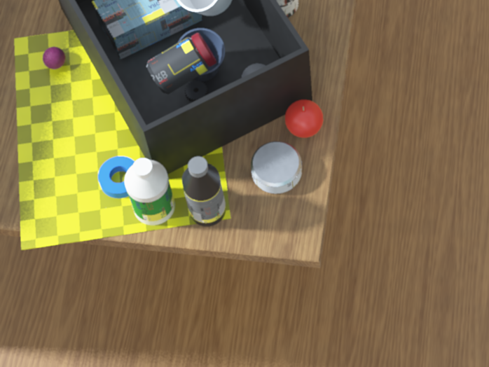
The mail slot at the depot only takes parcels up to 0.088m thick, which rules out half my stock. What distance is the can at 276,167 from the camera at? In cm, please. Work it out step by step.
Physical size ≈ 8.4 cm
Opposite edges: (251, 167), (301, 167)
Apparent size = 301 − 251 = 50 px
Focal length ≈ 1400 px
Depth = focal length × physical size ÷ apparent size = 1400 × 8.4 ÷ 50 = 235.2 cm
